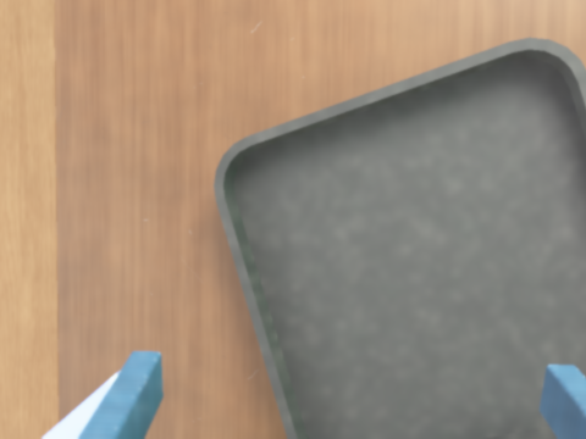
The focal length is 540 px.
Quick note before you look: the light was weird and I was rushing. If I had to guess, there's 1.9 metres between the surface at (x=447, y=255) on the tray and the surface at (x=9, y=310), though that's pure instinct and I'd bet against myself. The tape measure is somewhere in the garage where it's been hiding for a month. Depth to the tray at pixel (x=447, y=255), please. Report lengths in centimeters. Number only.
32.5
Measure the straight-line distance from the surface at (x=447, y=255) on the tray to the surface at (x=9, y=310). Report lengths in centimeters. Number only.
125.9
